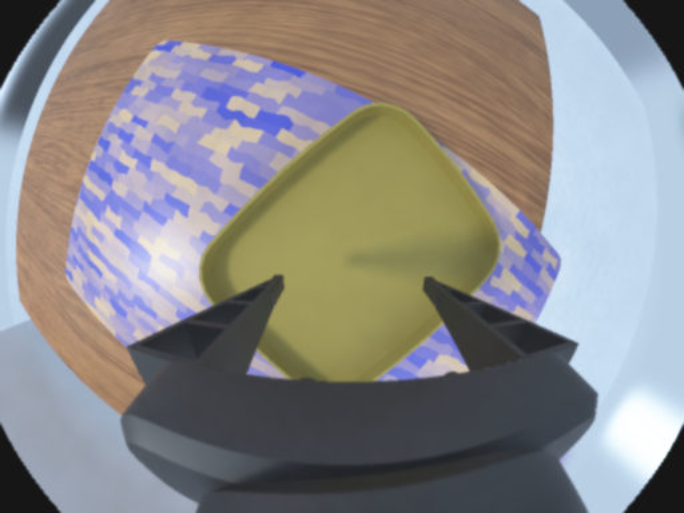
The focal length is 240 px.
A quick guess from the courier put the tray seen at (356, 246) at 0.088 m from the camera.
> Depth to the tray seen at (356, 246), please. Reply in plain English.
It's about 0.214 m away.
